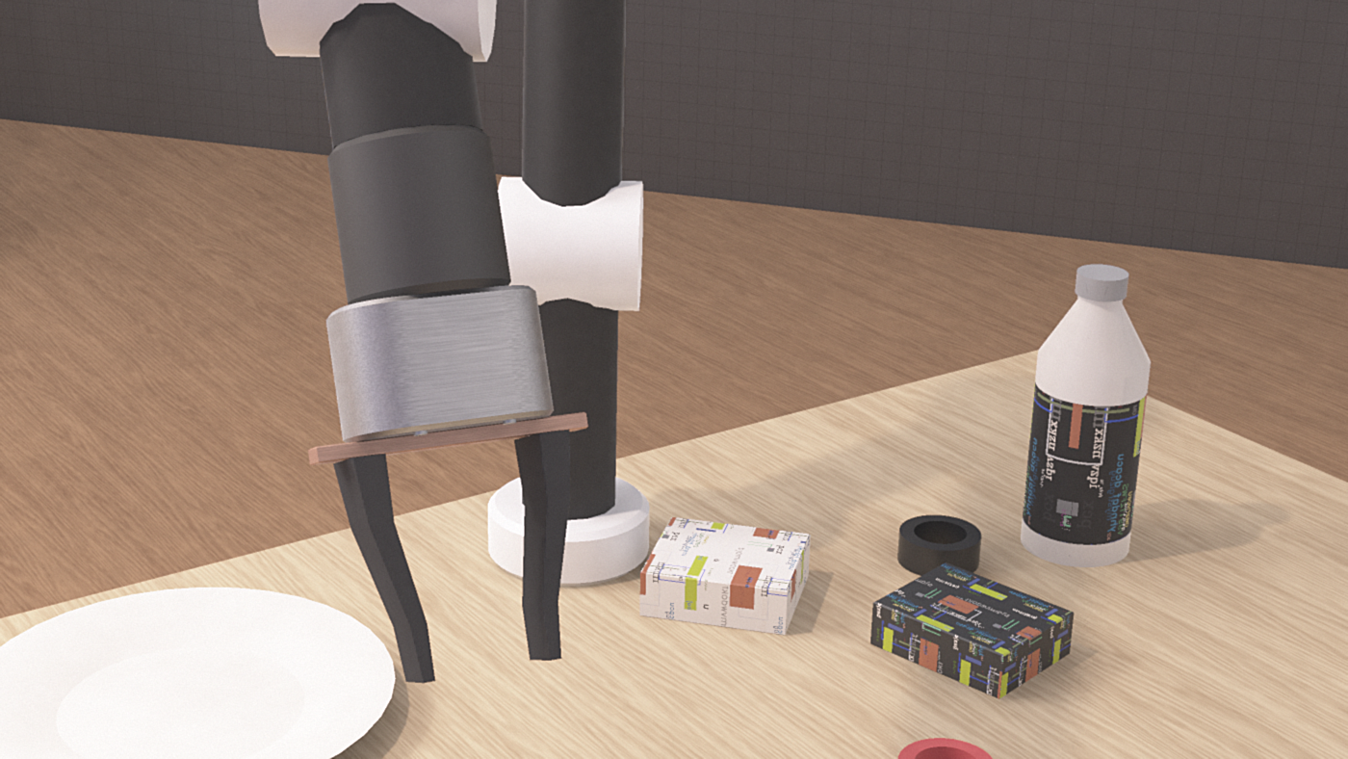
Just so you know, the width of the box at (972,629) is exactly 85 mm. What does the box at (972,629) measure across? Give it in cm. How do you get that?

True span = 8.5 cm (from the question)
Answer: 8.5 cm
